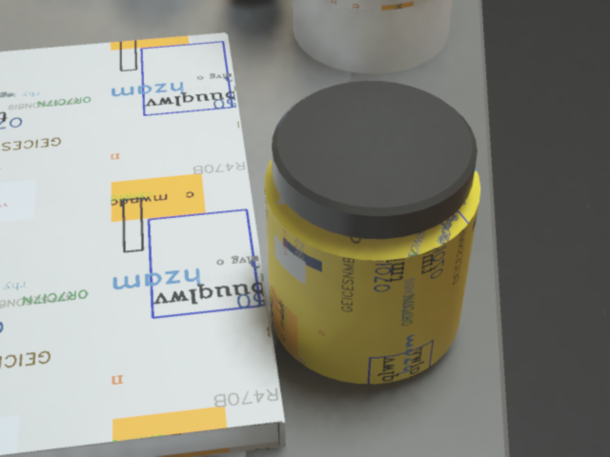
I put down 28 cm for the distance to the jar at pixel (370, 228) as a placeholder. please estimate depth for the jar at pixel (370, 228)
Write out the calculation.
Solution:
True size ≈ 7.5 cm
Endpoints: (267, 232), (474, 232)
Size in pixels = 474 − 267 = 207 px
Focal length ≈ 1010 px
Depth = focal length × true size ÷ size in pixels = 1010 × 7.5 ÷ 207 = 36.6 cm
